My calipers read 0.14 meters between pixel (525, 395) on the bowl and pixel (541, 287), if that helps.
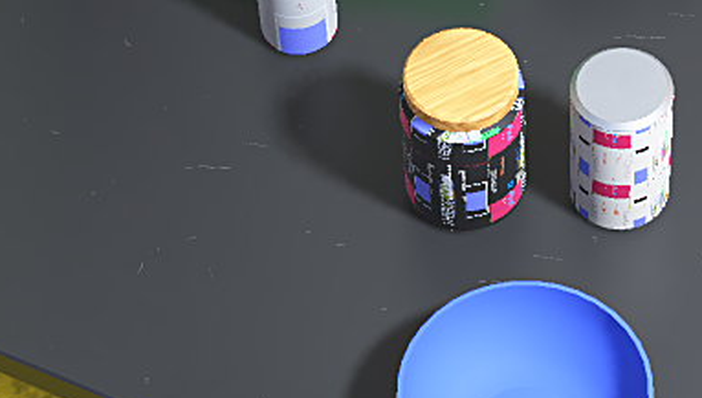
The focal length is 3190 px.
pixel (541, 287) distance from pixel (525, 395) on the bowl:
0.14 meters
